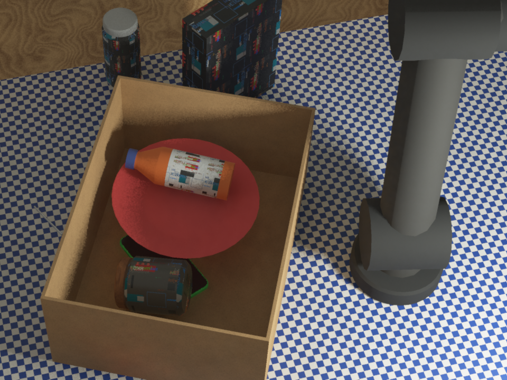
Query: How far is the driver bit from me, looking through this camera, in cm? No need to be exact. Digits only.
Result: 174
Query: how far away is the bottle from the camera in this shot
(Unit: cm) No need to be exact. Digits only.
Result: 164
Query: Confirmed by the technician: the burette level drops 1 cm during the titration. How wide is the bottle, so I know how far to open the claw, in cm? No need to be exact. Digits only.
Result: 5
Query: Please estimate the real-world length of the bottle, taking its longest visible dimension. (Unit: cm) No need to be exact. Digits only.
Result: 16
